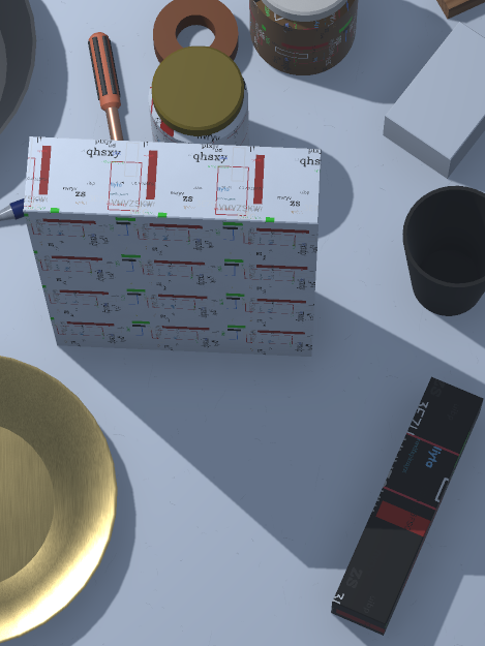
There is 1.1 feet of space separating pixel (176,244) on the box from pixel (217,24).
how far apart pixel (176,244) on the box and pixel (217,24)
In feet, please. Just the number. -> 1.1
